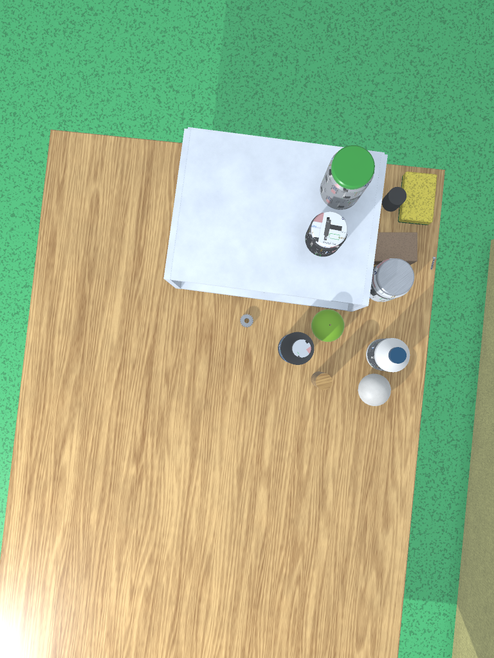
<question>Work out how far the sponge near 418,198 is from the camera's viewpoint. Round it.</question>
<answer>approx. 1.21 m</answer>
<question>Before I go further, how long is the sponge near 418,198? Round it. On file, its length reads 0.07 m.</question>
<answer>0.07 m</answer>
